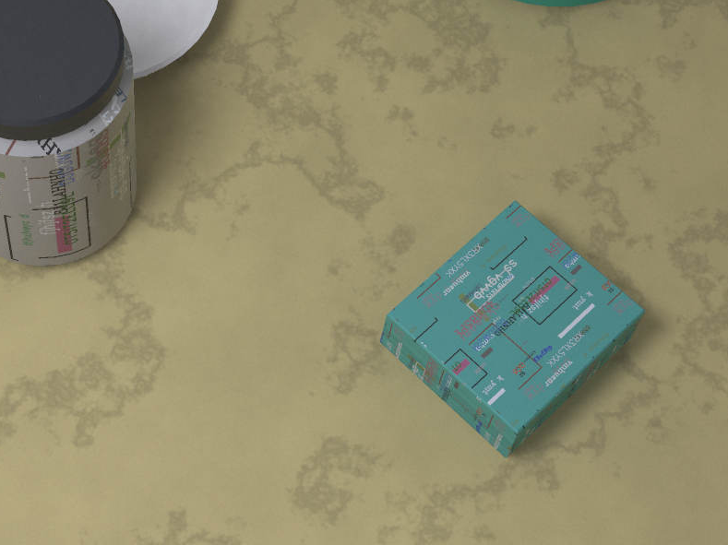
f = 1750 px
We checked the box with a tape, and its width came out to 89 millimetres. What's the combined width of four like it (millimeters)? 356
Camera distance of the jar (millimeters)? 703
